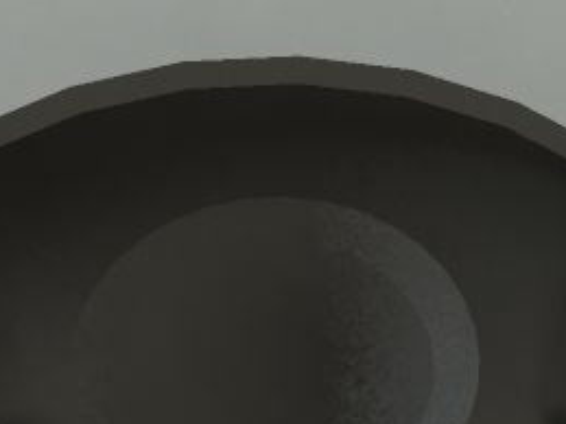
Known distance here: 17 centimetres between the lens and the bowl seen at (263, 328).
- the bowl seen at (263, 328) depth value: 17 centimetres.
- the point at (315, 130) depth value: 12.6 centimetres.
